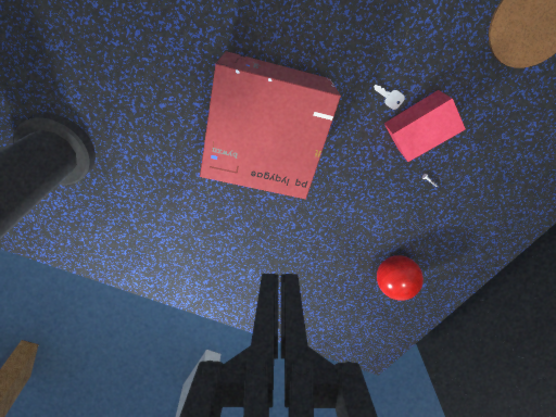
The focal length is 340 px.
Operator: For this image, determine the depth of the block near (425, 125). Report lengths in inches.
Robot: 15.4 inches
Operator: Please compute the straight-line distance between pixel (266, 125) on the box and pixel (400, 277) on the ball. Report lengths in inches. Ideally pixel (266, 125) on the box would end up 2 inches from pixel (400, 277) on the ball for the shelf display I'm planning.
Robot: 11.7 inches
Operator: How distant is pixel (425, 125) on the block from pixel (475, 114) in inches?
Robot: 3.3 inches
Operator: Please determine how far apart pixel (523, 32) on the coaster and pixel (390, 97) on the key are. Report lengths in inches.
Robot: 5.9 inches
